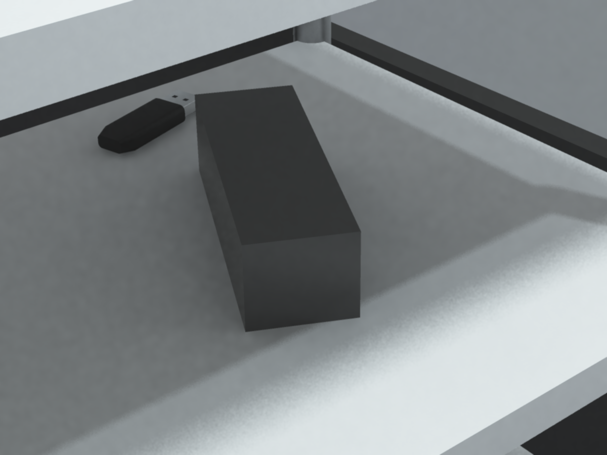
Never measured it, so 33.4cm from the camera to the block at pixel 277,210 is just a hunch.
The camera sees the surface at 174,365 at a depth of 36.8cm.
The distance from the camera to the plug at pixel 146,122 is 48.5cm.
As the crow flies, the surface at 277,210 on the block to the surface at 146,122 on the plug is 11.8cm.
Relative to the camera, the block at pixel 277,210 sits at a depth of 38.3cm.
